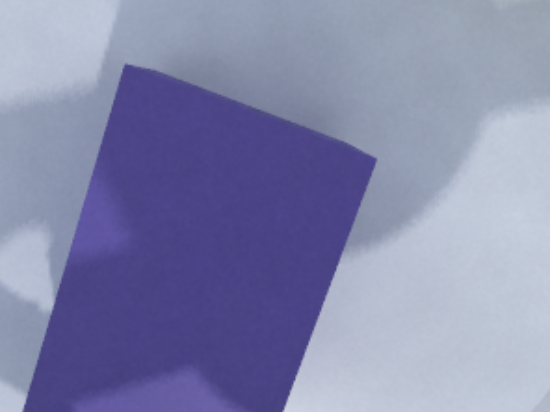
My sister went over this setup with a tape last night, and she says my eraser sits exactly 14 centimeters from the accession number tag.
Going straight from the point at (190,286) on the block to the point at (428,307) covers 6.6 centimeters.
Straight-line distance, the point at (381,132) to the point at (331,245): 4.1 centimeters.
